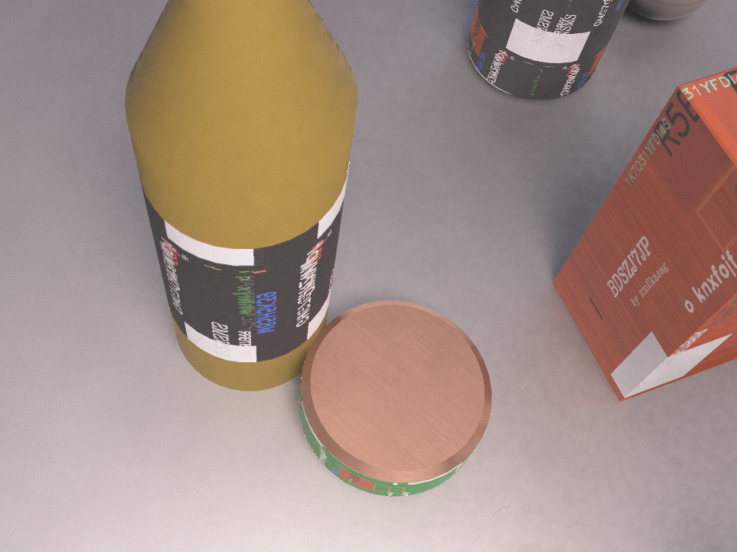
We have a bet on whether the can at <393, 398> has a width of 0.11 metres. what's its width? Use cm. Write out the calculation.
Depth ≈ 41.3 cm
Edge pixels: (299, 398), (491, 398)
Size in pixels = 491 - 299 = 192 px
Focal length ≈ 930 px
Actual size = depth · size in pixels / focal length = 41.3 · 192 / 930 = 8.5 cm
